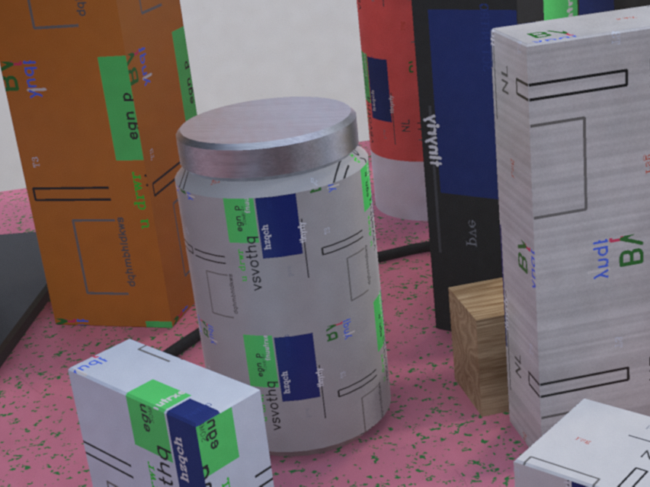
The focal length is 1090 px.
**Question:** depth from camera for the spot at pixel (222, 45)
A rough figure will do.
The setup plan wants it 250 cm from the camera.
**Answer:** around 321 cm

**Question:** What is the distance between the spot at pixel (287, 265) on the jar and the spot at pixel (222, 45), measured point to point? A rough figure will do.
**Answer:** around 287 cm

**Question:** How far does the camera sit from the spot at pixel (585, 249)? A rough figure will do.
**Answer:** around 40 cm

